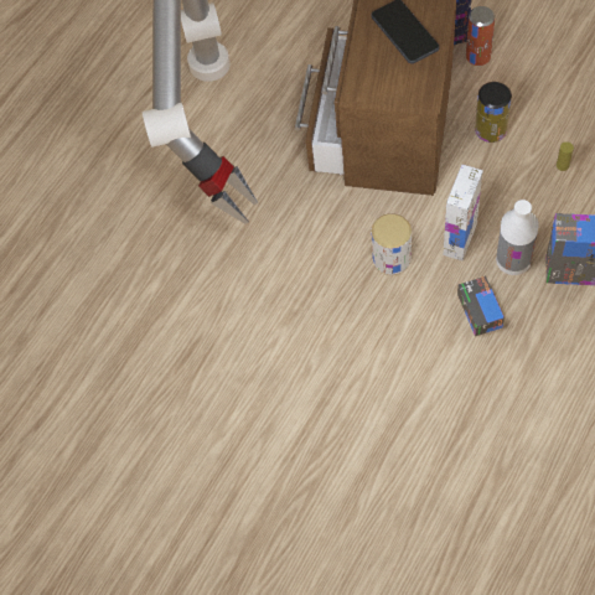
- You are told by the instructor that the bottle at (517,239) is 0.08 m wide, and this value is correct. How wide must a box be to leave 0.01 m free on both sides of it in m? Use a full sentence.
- It works out to 0.1 m.
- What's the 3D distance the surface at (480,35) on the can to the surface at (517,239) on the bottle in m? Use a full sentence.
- The 3D distance between the surface at (480,35) on the can and the surface at (517,239) on the bottle comes to 0.64 m.
